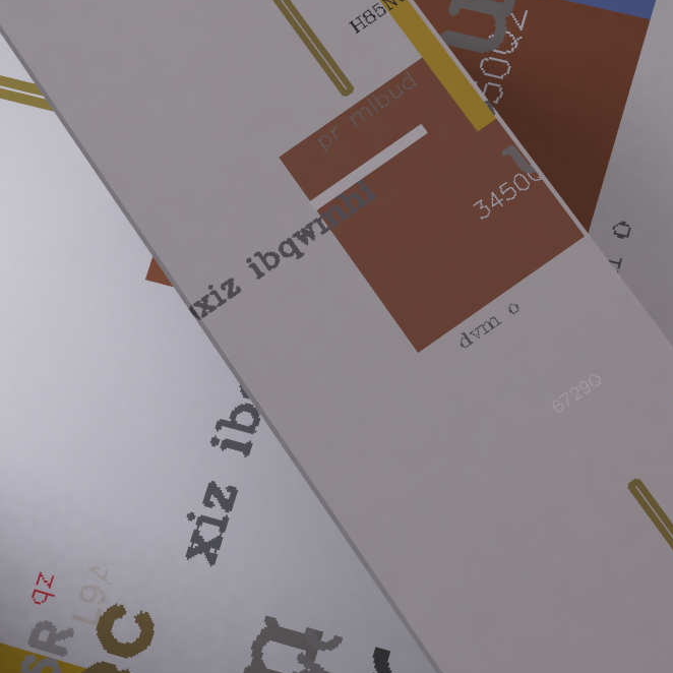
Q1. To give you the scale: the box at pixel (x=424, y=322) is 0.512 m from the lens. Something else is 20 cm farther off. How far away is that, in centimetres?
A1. 71.2 cm

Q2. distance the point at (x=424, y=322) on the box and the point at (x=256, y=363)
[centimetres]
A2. 3.4 cm

